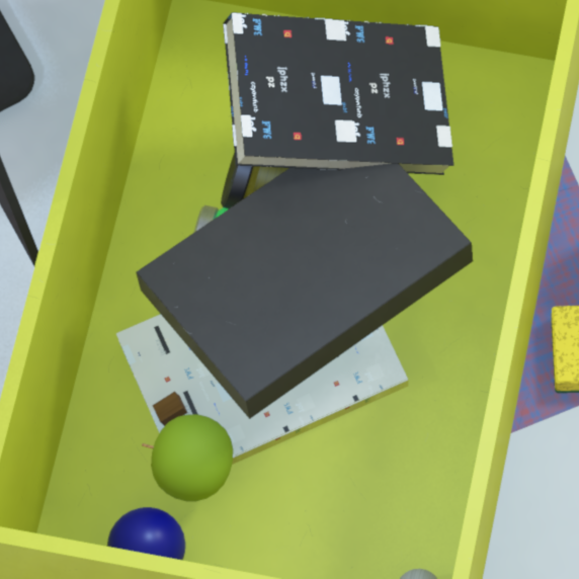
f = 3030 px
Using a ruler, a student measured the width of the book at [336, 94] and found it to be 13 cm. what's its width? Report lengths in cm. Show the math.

True size = 13.0 cm, as given
So the width is 13.0 cm.
